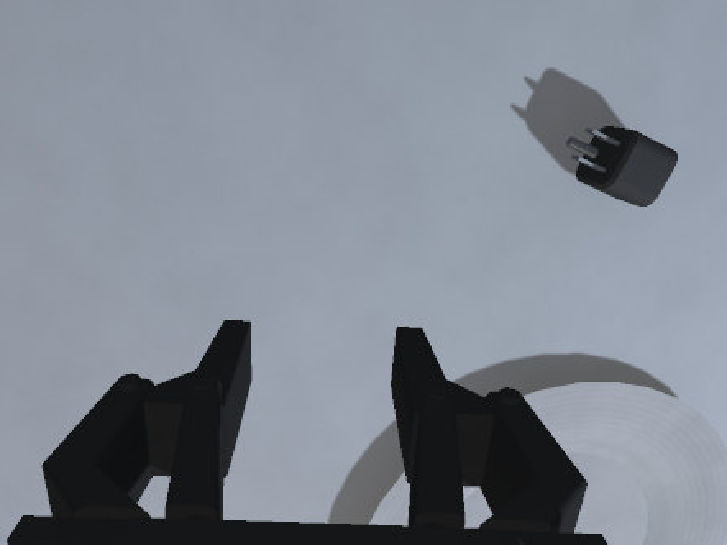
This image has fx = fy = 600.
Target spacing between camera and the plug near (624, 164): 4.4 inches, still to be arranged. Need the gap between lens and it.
10.9 inches
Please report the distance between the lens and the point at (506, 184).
11.9 inches
